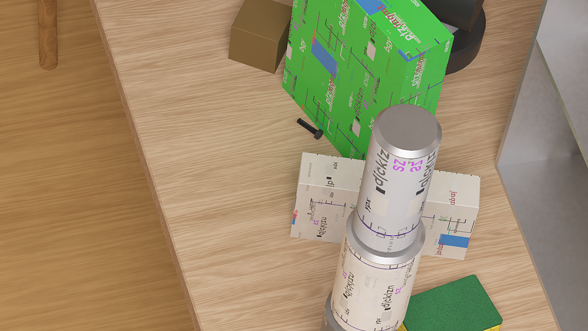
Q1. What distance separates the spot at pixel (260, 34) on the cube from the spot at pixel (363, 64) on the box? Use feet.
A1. About 0.6ft.

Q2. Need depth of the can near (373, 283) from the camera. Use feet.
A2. About 4.8ft.

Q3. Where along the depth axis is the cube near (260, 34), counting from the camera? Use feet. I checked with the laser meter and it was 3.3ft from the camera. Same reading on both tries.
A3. 3.3ft.

